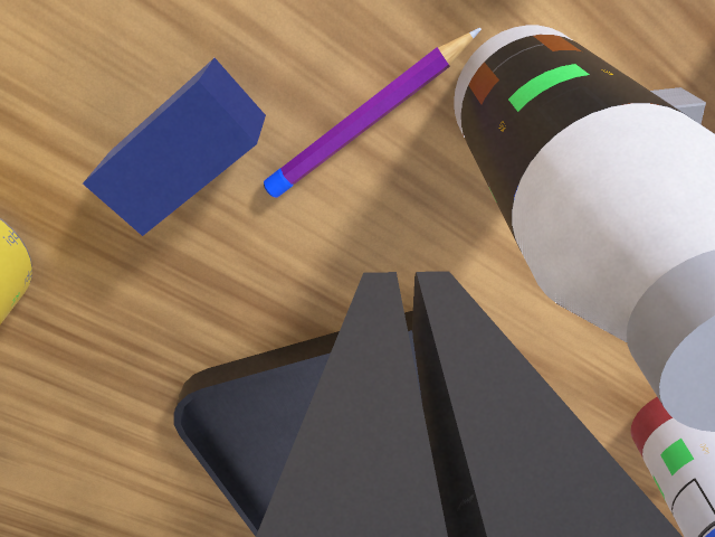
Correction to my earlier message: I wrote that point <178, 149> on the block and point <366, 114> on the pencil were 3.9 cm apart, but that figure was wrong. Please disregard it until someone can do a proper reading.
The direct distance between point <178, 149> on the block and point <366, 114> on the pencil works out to 6.6 cm.
